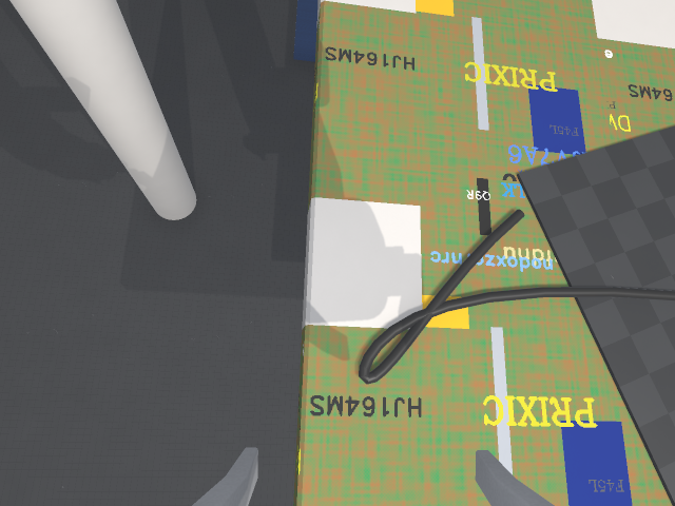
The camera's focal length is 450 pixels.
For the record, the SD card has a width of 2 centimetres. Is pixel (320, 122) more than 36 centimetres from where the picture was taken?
no
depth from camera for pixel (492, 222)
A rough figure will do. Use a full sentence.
The range from the camera to pixel (492, 222) is 24 centimetres.
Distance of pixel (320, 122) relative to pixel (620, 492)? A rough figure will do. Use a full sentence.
From pixel (620, 492) to pixel (320, 122) it is 23 centimetres.
